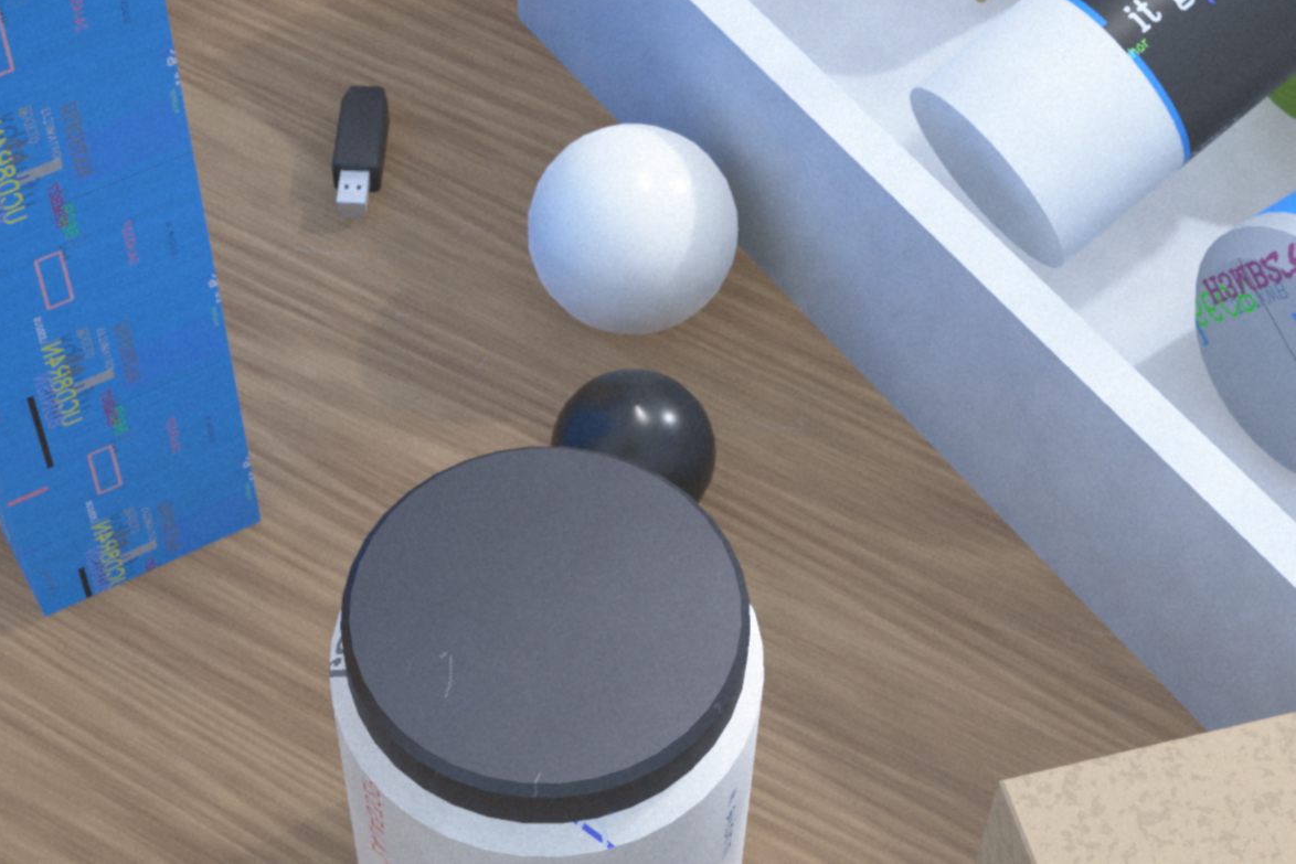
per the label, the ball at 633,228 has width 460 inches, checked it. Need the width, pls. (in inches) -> I think there's been a mix-up: it looks like 2.2 inches, not 460 inches.
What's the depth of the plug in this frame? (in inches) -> 28.6 inches
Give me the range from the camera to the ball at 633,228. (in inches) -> 25.9 inches
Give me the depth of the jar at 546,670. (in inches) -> 19.5 inches
